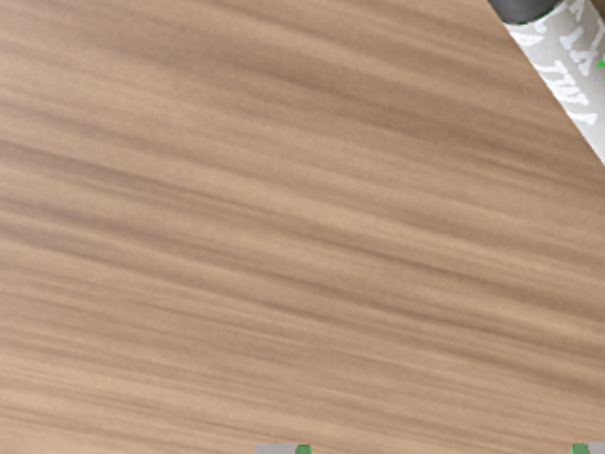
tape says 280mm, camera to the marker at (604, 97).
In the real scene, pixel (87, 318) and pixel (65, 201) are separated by 62mm, point to point.
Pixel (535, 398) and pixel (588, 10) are 201mm apart.
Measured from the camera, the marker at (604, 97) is 280mm away.
